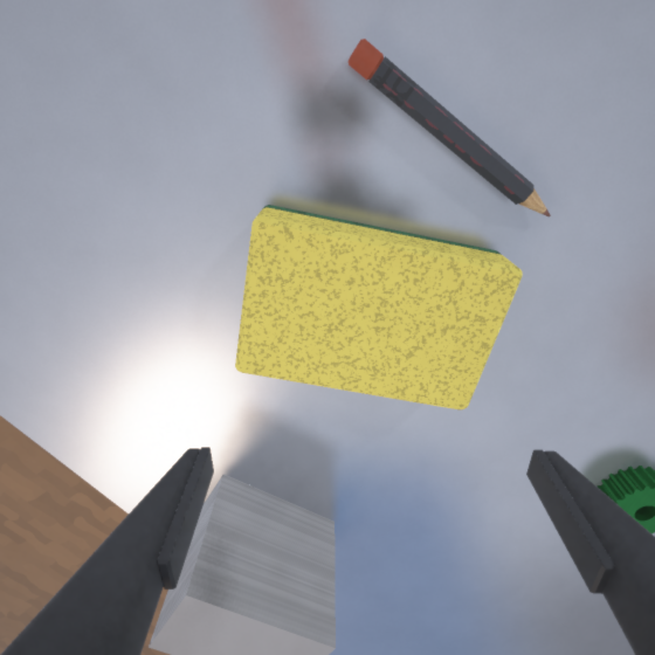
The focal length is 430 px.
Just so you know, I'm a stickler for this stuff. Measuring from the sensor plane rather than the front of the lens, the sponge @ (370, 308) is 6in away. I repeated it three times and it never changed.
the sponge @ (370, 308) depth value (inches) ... 6
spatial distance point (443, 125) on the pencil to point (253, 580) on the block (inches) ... 8
